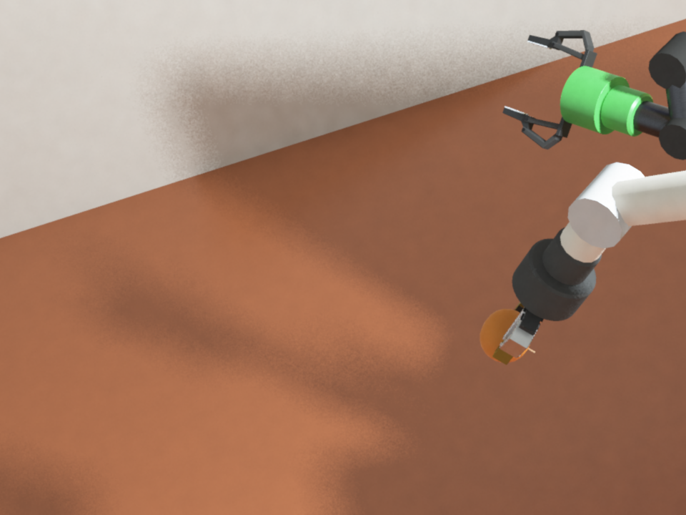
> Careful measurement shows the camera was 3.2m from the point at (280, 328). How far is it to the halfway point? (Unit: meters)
1.6m
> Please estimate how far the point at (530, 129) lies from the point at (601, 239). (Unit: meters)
Roughly 0.46m
